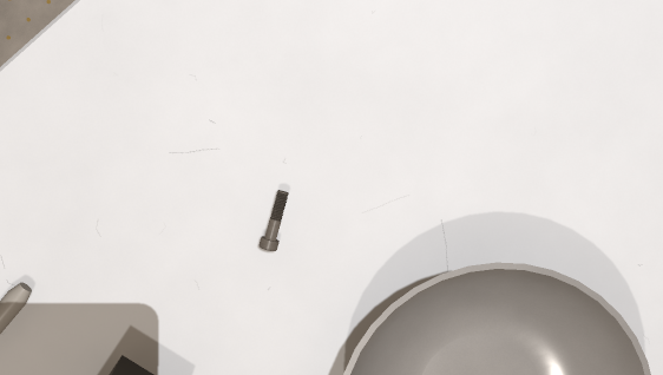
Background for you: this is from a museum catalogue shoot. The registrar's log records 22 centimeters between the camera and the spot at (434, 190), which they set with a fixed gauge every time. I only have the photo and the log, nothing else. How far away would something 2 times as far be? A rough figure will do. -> 44 centimeters.
